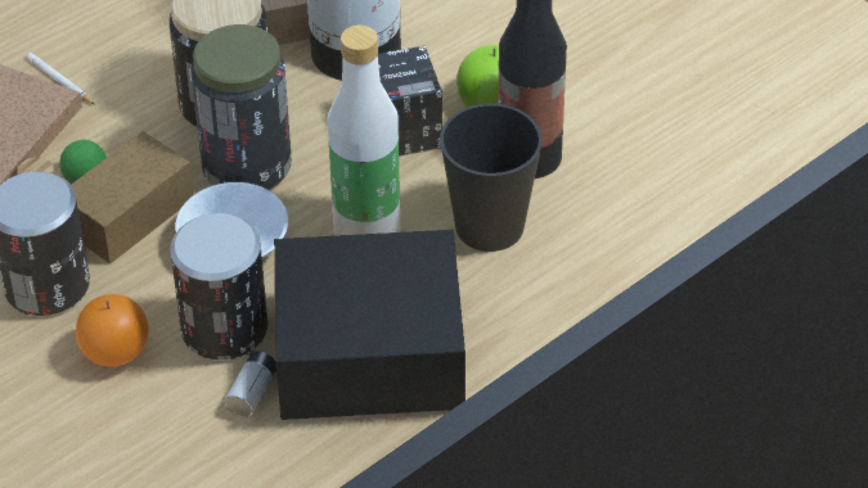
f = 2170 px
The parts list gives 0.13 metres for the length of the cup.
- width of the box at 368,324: 0.15 metres
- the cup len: 0.13 metres
